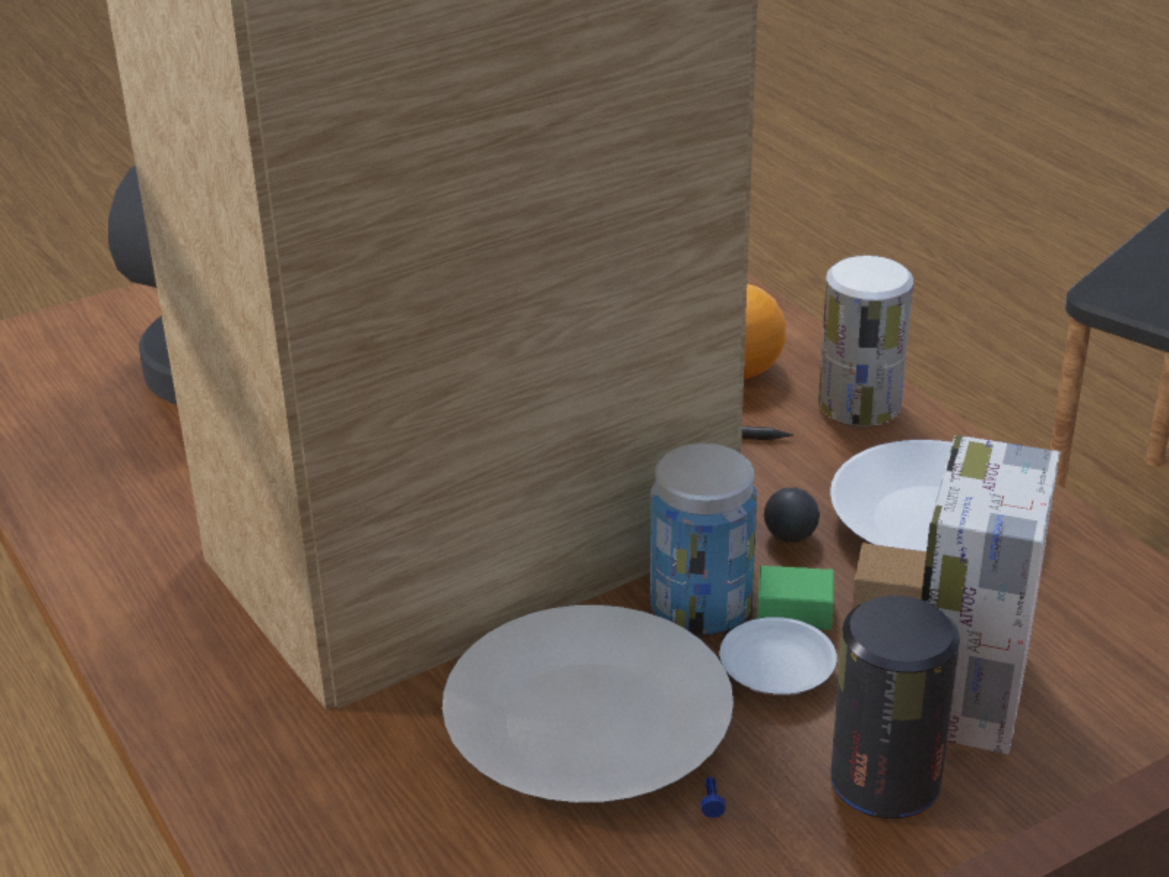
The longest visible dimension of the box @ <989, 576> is 0.187 m.
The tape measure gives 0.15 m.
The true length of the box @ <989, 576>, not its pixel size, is 0.15 m.
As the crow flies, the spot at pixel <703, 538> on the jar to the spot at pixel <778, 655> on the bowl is 0.078 m.
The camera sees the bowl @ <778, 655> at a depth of 0.926 m.
